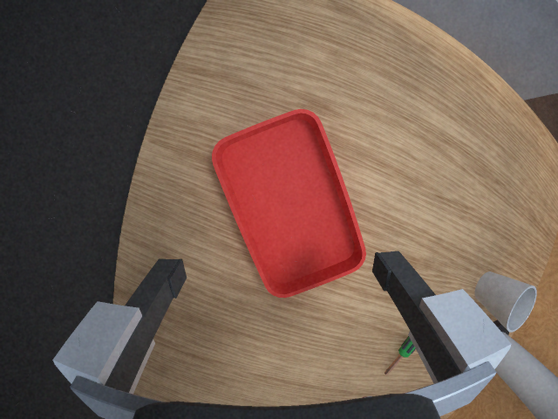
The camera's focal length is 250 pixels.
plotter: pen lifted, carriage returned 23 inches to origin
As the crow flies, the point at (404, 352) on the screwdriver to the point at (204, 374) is 11 inches.
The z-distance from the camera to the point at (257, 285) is 10.4 inches.
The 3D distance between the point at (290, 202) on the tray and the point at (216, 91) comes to 5.5 inches.
